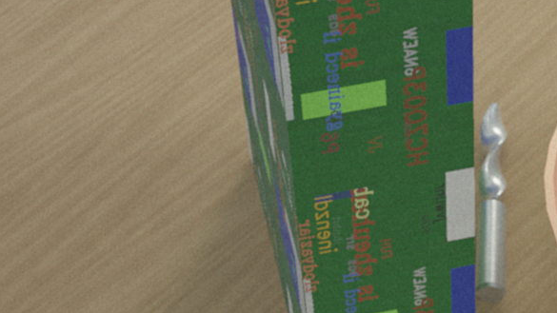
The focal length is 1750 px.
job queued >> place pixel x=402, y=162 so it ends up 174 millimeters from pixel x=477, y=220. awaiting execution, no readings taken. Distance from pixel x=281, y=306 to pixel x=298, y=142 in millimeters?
About 164 millimeters.
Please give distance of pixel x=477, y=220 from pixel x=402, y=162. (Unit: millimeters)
About 160 millimeters.
